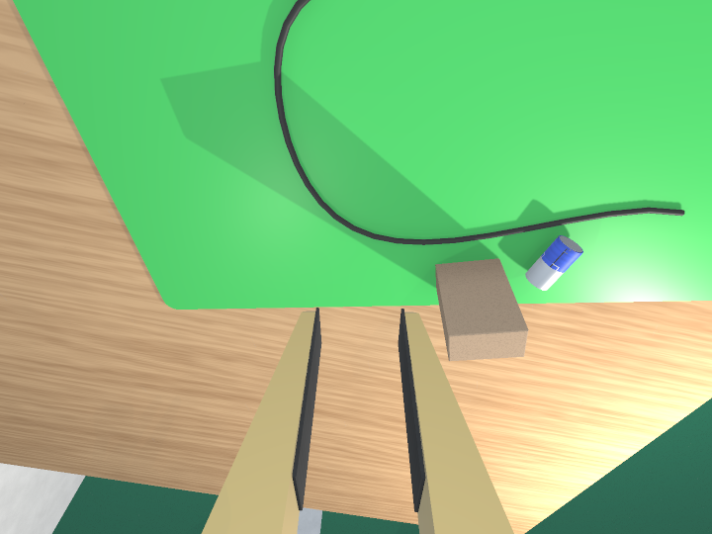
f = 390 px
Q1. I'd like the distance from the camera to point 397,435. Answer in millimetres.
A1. 615 mm

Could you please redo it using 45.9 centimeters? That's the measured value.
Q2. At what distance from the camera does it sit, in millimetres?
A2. 459 mm

